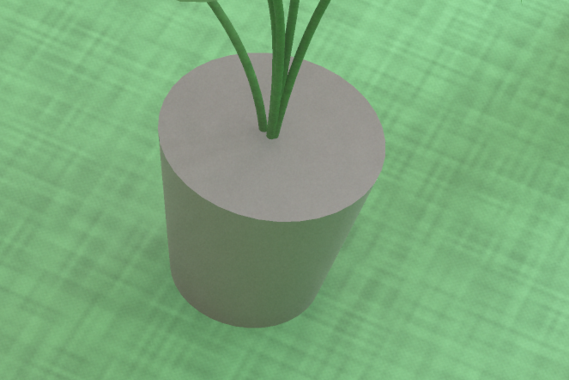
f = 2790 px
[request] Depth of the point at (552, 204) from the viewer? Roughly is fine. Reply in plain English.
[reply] The depth is 1.4 metres.
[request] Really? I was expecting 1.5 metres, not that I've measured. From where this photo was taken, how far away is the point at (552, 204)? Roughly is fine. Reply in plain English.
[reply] 1.4 metres.
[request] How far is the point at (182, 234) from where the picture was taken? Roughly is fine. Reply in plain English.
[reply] That's 1.2 metres.
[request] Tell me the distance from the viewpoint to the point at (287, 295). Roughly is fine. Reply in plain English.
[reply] Its depth is about 1.3 metres.
